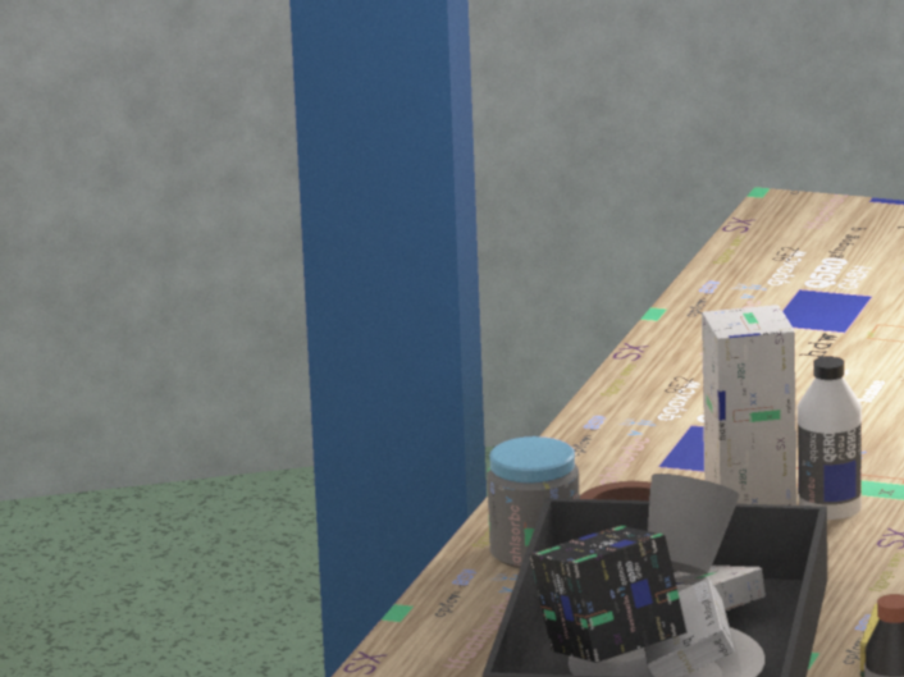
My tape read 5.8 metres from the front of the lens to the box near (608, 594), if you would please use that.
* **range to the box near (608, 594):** 5.8 metres
